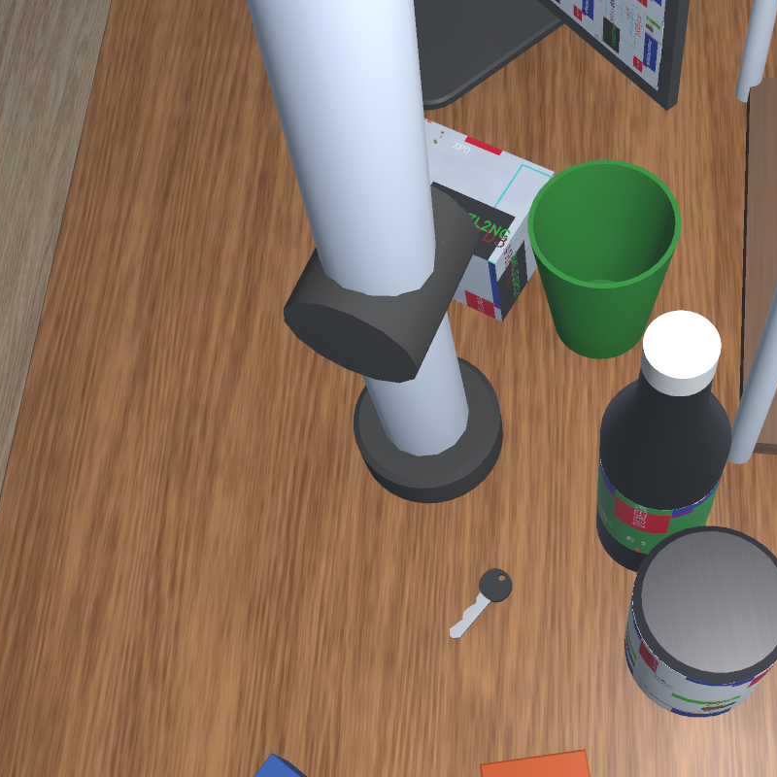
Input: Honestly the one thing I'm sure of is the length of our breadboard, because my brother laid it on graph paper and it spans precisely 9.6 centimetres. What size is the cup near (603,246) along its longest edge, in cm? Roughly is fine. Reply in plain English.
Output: The span of the cup near (603,246) along its longest direction is 11 centimetres.
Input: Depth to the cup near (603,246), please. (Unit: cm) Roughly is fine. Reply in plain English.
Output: The range from the camera to the cup near (603,246) is 69 centimetres.
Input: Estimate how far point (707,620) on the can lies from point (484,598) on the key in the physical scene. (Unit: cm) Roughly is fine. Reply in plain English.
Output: A string stretched from point (484,598) on the key to point (707,620) on the can would measure 16 centimetres.
